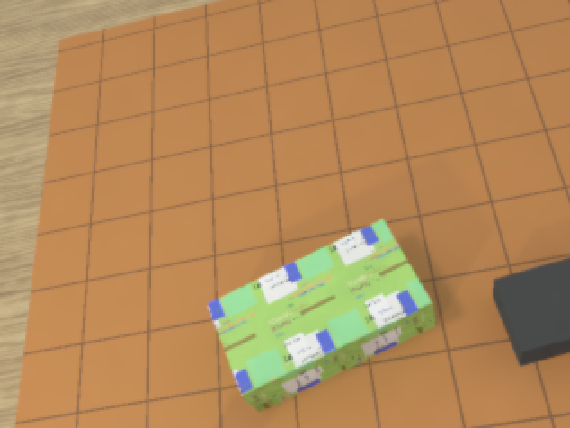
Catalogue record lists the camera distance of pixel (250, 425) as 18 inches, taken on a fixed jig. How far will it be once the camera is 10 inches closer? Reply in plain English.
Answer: That comes to 8 inches.
